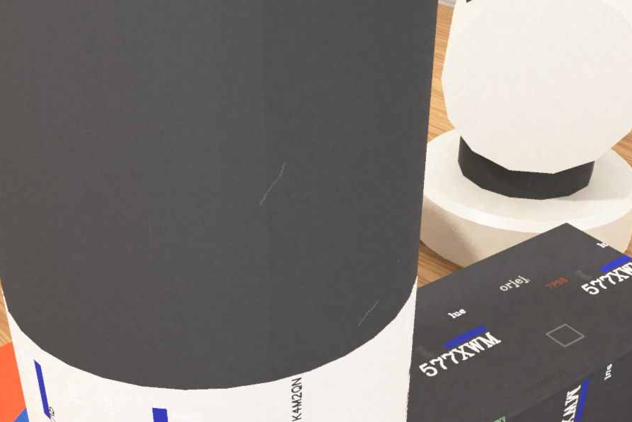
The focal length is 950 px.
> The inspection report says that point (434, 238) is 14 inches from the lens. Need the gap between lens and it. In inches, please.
14 inches
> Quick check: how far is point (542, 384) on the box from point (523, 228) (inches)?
4.8 inches
